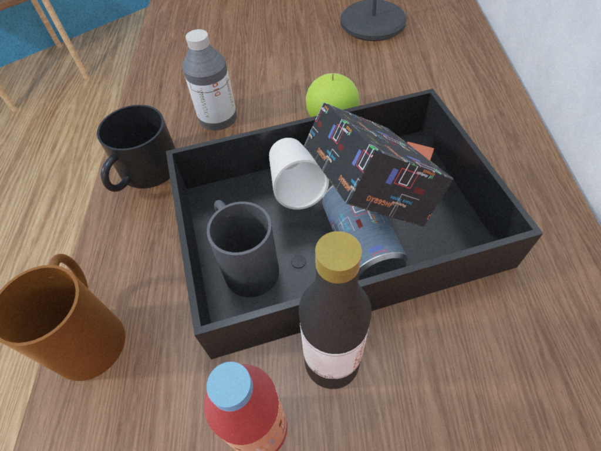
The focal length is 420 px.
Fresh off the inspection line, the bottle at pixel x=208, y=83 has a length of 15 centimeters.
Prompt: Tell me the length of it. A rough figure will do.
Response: 15 centimeters

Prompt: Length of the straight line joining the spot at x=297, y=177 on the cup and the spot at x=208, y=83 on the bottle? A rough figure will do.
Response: 19 centimeters

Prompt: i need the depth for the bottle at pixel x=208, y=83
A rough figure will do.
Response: 61 centimeters

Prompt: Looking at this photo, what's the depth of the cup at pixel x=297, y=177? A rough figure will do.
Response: 59 centimeters

